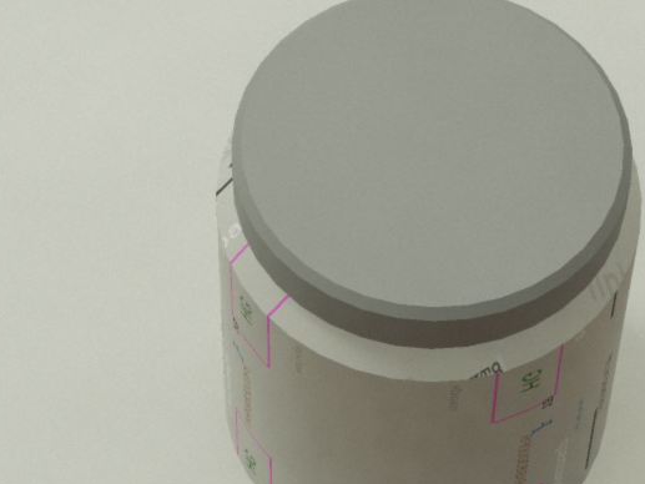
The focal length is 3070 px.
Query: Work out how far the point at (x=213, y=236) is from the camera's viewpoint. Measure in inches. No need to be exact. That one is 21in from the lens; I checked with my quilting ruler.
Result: 21in, going by the figure you gave.
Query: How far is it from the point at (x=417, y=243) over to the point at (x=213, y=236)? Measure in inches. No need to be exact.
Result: Straight line: 4in.
